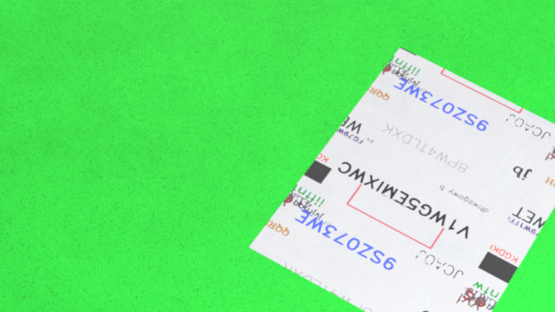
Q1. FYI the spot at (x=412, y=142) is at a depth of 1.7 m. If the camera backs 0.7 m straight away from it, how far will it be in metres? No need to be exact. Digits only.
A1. 2.4

